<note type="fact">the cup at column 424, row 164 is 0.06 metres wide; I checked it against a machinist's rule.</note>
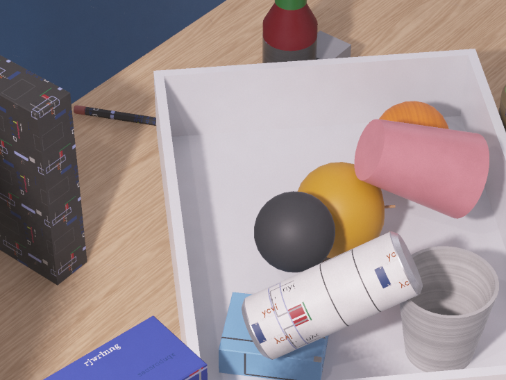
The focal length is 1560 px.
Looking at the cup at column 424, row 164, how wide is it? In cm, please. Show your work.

Real span = 6.0 cm, as given
Answer: 6.0 cm
